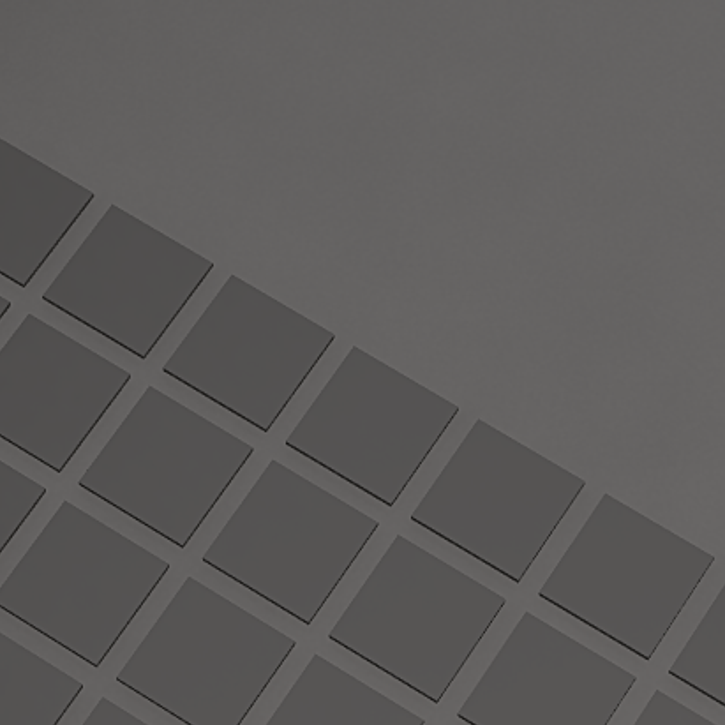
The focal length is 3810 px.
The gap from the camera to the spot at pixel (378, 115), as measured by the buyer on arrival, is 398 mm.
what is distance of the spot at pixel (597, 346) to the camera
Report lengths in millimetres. 387 mm
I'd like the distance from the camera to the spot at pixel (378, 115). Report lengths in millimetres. 398 mm
